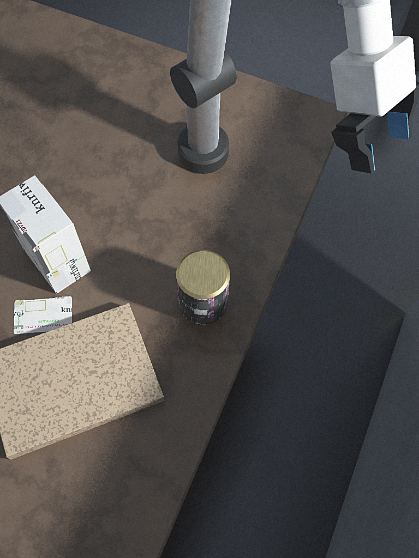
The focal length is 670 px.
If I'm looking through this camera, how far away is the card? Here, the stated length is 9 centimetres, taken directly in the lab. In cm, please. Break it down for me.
Real size = 9.0 cm (as stated)
Opposite edges: (14, 317), (71, 313)
Size in pixels = sqrt((71 - 14)^2 + (317 - 313)^2) = 57 px
Depth = focal length * real size / size in pixels = 670 * 9.0 / 57 = 105.8 cm
